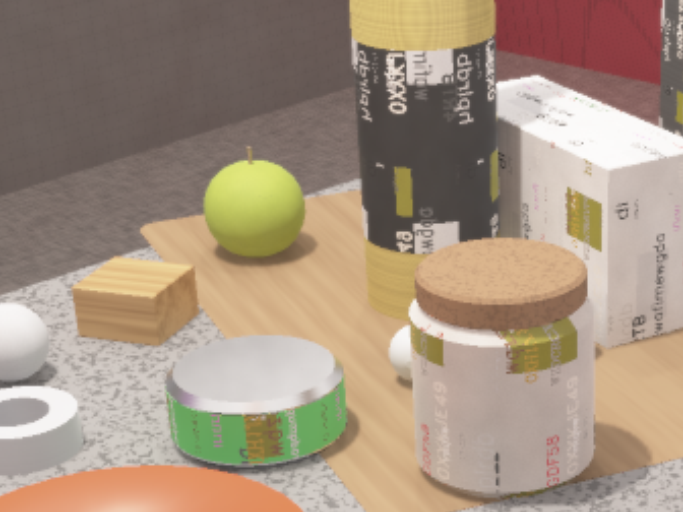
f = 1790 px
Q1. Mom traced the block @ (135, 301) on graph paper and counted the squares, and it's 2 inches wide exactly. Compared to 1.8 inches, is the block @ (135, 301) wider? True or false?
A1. True.

